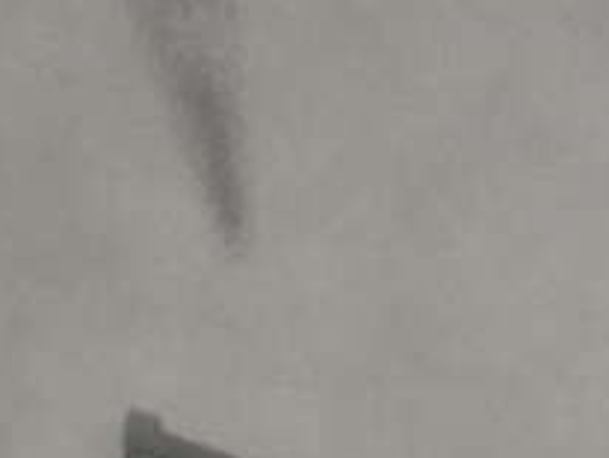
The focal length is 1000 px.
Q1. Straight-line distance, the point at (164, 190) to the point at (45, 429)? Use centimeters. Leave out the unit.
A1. 5.3

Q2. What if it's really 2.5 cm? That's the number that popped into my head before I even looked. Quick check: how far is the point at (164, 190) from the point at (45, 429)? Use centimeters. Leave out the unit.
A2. 5.3

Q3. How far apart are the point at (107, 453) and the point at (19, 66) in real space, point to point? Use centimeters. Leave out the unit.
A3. 7.6

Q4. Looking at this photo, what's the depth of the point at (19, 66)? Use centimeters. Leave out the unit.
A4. 20.3

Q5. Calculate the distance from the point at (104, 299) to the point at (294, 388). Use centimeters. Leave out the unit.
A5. 4

